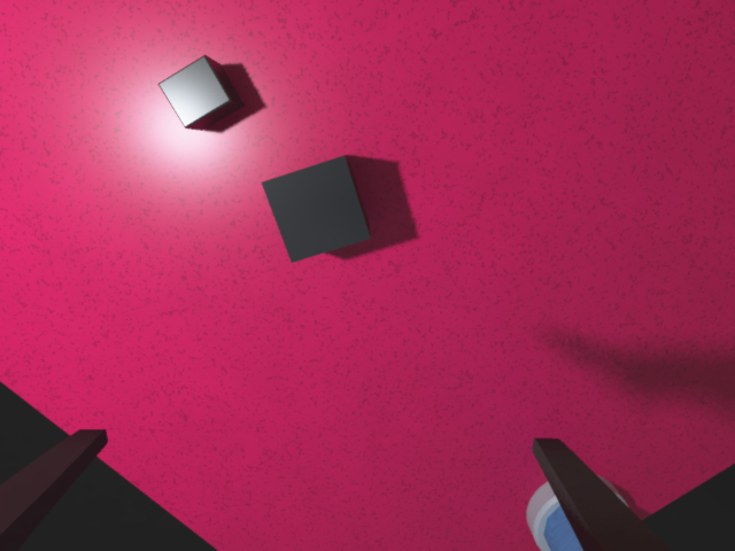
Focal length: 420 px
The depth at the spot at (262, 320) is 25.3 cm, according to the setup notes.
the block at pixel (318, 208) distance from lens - 19.5 cm.
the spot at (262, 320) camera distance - 25.3 cm.
